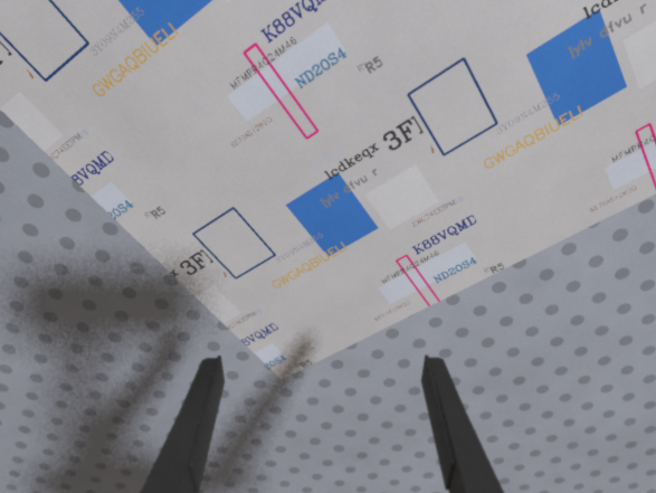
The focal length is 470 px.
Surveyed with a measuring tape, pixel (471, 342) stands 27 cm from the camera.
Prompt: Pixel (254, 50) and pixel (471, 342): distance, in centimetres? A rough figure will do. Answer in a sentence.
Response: It comes to 19 cm.

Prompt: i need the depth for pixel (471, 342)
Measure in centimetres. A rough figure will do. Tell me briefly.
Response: 27 cm, as you mentioned.

